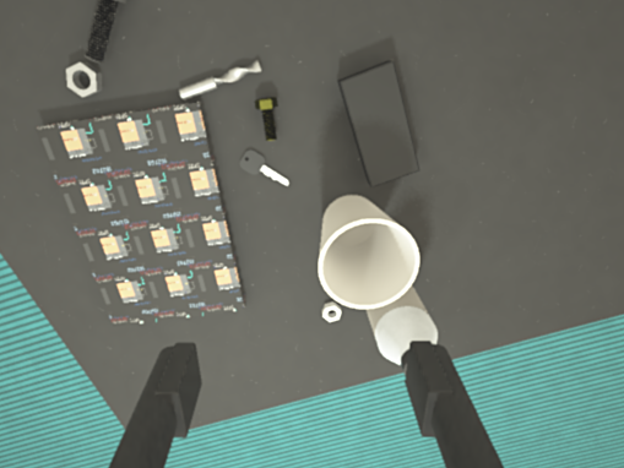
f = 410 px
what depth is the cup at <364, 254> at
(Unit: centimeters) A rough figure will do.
Around 44 cm.
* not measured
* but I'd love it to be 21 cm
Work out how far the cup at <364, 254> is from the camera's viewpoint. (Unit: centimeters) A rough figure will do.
It's 44 cm away.
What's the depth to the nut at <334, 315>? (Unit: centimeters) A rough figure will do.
Depth: 50 cm.
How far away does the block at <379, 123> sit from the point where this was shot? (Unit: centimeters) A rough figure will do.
Estimated at 39 cm.
